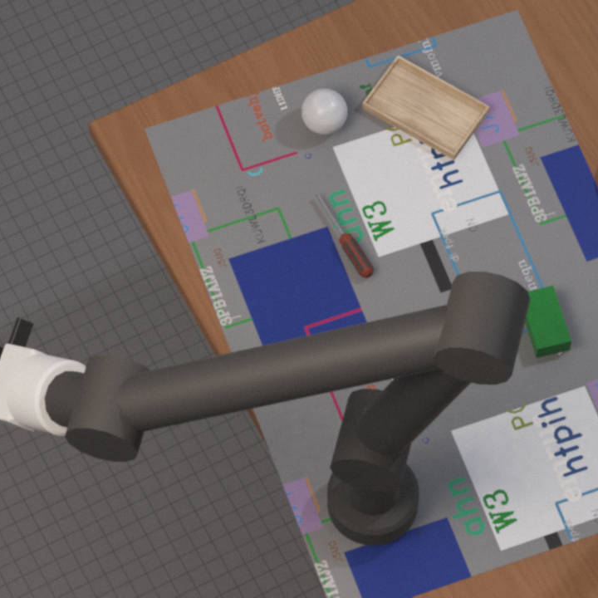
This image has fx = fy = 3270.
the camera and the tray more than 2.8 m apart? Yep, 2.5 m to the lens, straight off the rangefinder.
No.
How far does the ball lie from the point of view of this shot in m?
2.5
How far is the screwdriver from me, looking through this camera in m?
2.4
